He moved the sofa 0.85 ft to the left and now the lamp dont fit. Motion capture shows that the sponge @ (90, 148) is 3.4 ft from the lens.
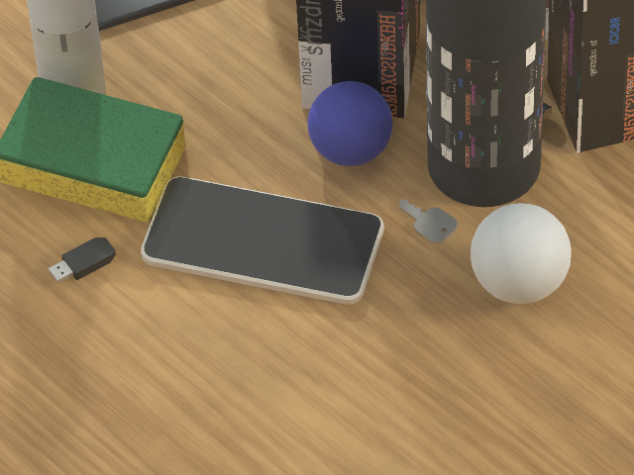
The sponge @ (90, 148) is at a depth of 3.4 ft.
